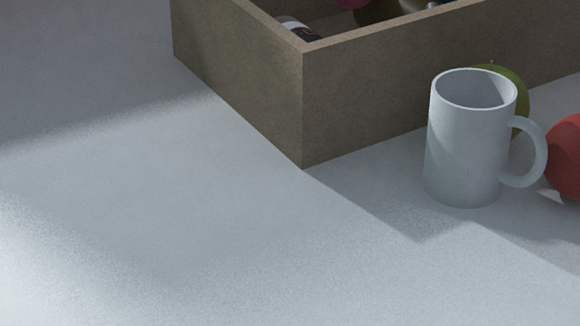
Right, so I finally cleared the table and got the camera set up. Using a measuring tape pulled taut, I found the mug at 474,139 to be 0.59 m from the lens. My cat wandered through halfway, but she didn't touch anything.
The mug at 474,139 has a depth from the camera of 0.59 m.
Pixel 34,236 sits 0.597 m from the camera.
